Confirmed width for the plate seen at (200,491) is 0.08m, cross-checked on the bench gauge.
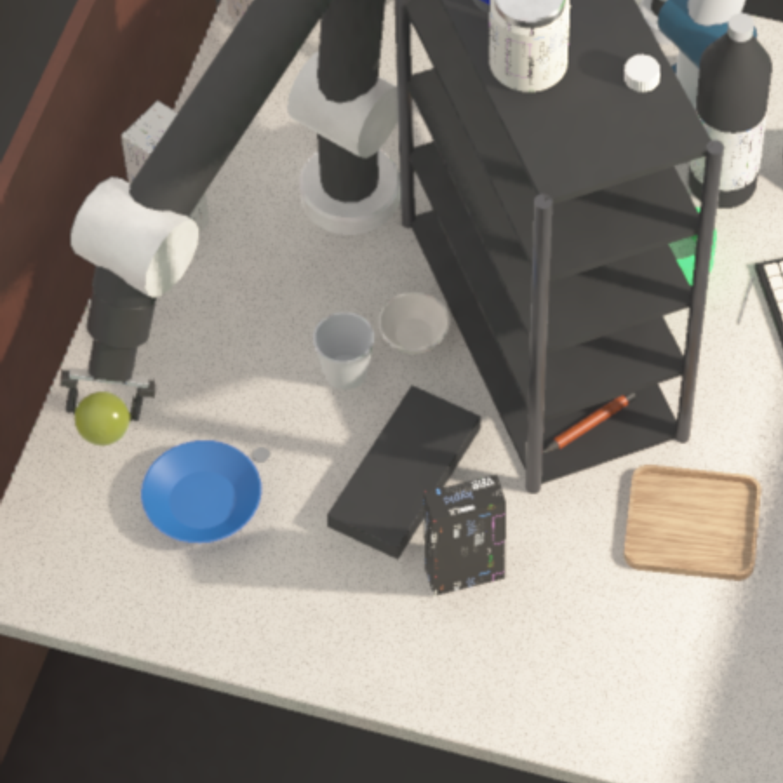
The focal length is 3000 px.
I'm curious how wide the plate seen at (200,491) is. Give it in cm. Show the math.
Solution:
Physical size = 8.0 cm (as stated)
No estimate is needed, so the answer is 8.0 cm.
